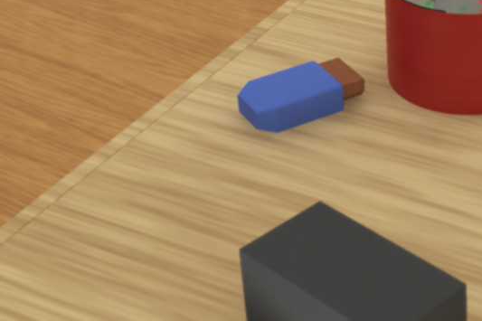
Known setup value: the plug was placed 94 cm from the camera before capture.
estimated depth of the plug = 94 cm
